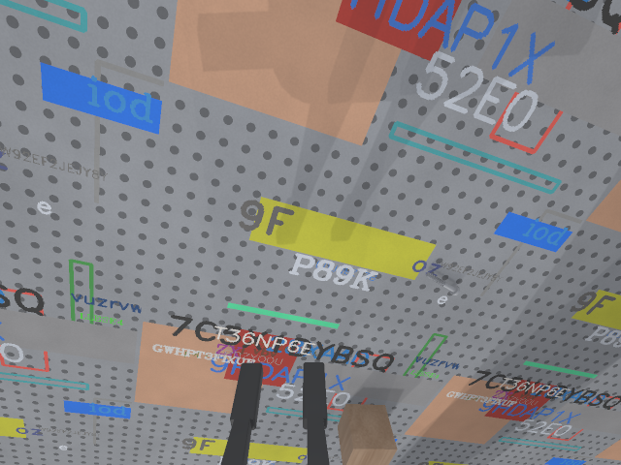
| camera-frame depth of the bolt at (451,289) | 0.18 metres |
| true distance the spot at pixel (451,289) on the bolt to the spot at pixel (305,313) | 0.09 metres |
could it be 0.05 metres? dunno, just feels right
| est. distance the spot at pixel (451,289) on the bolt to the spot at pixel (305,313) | 0.09 metres |
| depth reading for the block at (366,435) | 0.22 metres |
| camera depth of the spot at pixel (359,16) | 0.11 metres |
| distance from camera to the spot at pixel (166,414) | 0.23 metres |
